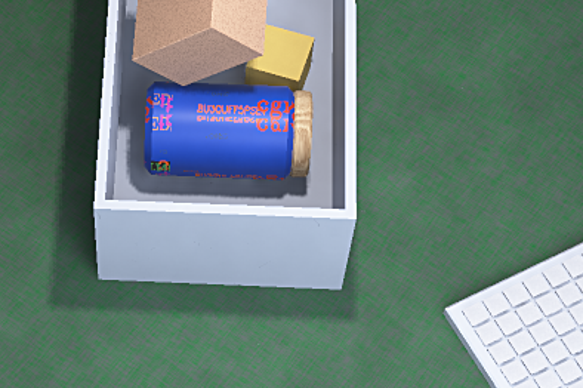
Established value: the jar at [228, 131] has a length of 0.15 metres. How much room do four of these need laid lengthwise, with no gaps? 0.6 metres
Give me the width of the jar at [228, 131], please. 0.08 metres
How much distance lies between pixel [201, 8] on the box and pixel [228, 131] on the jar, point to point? 0.13 metres
